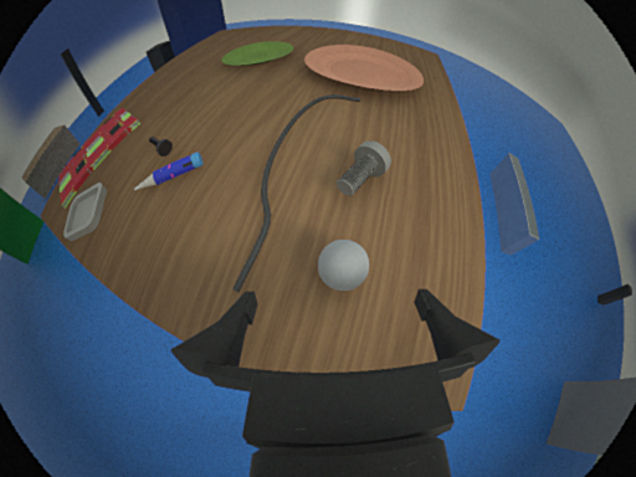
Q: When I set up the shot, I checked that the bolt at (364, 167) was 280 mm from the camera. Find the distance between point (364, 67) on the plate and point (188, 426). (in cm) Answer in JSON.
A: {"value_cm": 191.5}
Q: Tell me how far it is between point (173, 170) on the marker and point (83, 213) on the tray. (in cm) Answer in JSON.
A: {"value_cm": 27}
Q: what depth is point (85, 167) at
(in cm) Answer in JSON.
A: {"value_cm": 32.1}
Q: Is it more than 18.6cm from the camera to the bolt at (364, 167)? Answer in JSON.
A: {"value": true}
